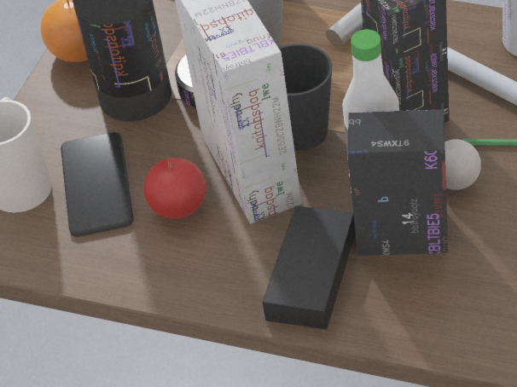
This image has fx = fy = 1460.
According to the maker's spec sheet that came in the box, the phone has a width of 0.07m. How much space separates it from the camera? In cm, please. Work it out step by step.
Actual span = 7.0 cm (from the question)
Edges: (65, 188), (127, 180)
Span in the image = sqrt((127 - 65)^2 + (188 - 180)^2) = 63 px
Distance = focal length * actual span / span in the image = 1460 * 7.0 / 63 = 162.2 cm
